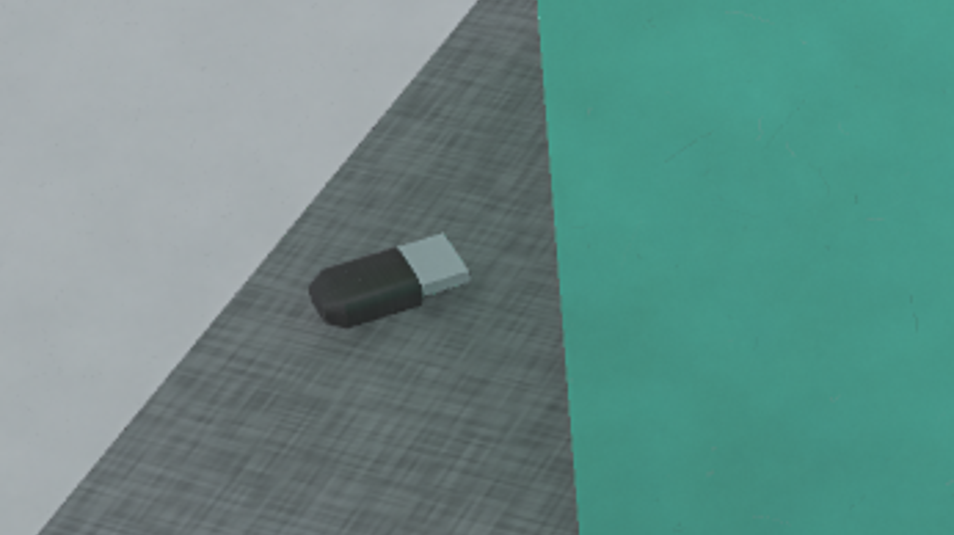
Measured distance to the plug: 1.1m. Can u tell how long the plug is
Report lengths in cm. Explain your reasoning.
Depth = 110.0 cm (your figure)
Opposite edges: (315, 304), (460, 259)
Apparent size = √((460 - 315)² + (304 - 259)²) = 152 px
Focal length ≈ 3750 px
Physical size = depth × apparent size / focal length = 110.0 × 152 / 3750 = 4.5 cm
